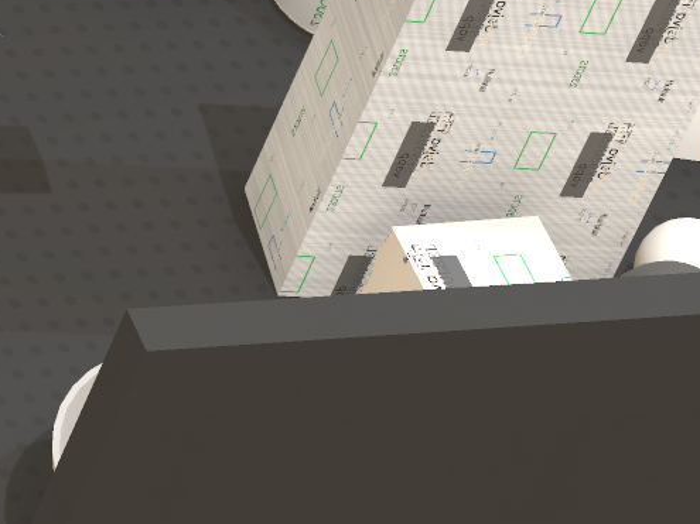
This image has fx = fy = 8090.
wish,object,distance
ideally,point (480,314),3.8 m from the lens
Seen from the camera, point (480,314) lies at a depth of 2.88 m.
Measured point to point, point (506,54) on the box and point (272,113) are 0.19 m apart.
